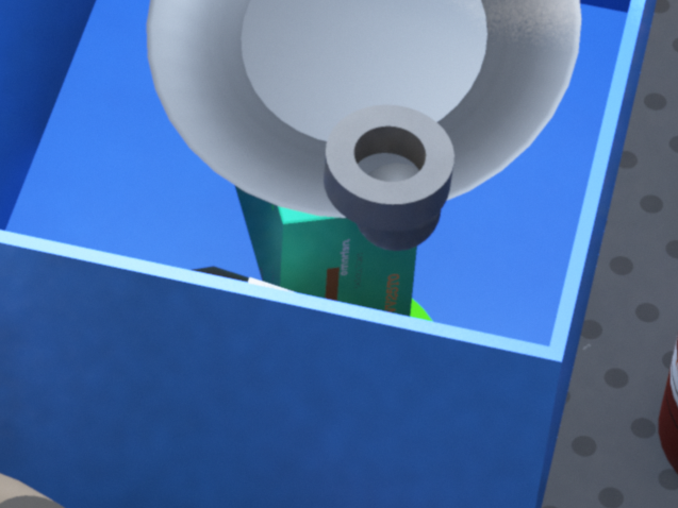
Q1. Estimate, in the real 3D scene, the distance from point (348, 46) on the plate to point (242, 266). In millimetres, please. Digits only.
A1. 133

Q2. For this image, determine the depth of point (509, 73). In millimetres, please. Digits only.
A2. 1282

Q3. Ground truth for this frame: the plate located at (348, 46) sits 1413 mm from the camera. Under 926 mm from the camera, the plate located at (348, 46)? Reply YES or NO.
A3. NO

